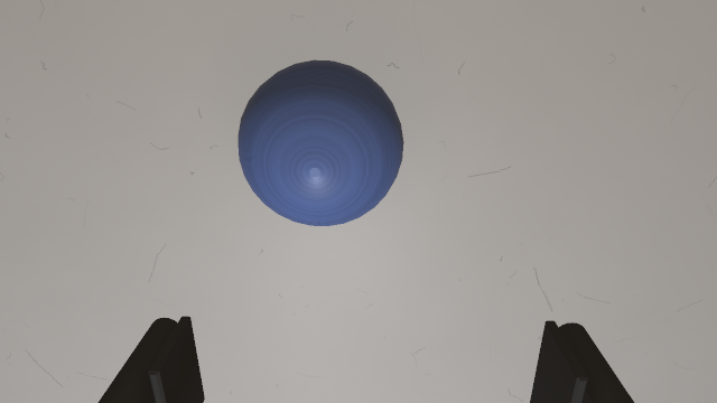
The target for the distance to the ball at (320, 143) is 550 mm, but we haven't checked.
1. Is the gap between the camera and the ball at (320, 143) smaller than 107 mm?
no
